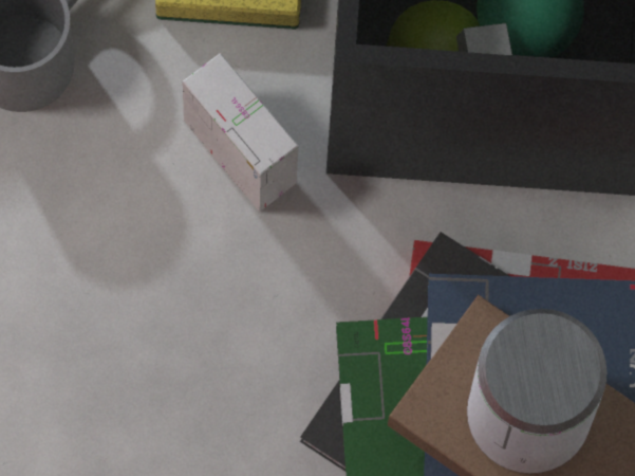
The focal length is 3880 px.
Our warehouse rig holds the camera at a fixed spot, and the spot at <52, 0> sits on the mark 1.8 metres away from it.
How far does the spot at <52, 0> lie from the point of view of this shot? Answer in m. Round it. I'll go with the given 1.8 metres.
